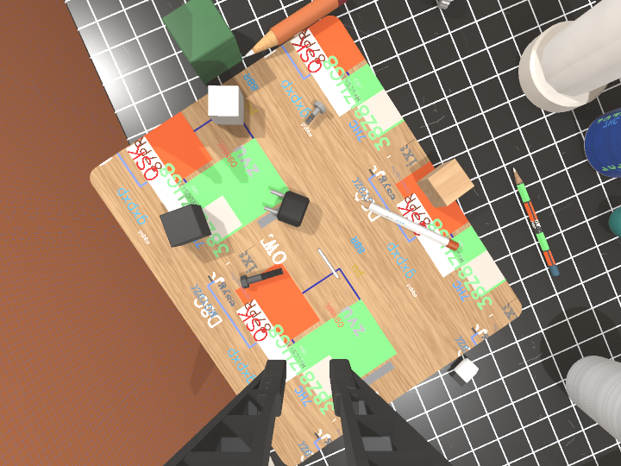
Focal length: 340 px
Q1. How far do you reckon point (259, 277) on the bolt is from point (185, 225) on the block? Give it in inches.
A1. Approx. 3.6 inches

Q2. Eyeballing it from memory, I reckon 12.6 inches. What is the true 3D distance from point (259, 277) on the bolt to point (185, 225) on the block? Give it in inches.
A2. Approx. 3.6 inches

